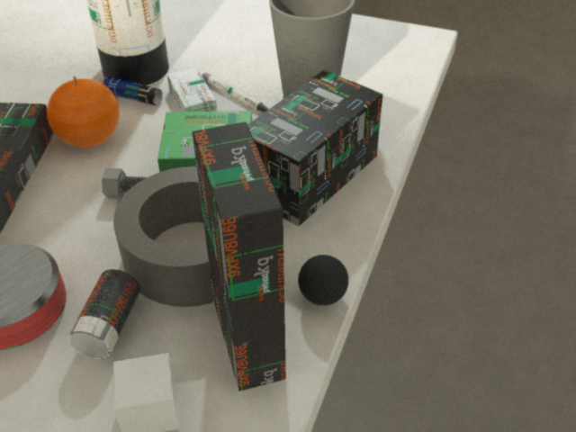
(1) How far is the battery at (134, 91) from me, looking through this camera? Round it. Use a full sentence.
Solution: The range from the camera to the battery at (134, 91) is 29 inches.
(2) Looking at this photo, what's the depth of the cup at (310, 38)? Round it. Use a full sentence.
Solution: The cup at (310, 38) is at a depth of 27 inches.
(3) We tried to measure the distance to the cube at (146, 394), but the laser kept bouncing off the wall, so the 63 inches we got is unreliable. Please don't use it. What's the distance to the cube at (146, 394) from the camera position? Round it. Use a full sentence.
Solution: The camera sees the cube at (146, 394) at a depth of 18 inches.
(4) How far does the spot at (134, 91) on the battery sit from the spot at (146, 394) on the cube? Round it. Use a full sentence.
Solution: In the real scene, the spot at (146, 394) on the cube and the spot at (134, 91) on the battery are separated by 15 inches, point to point.
